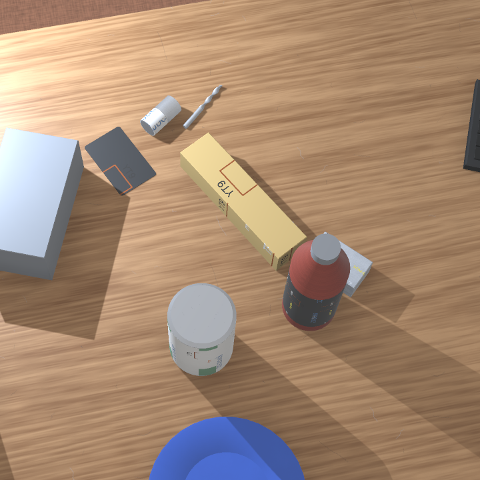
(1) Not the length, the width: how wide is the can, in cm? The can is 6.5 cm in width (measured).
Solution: 6.5 cm
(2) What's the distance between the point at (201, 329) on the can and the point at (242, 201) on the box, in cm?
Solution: Approx. 19 cm
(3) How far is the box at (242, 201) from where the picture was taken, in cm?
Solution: Approx. 111.2 cm
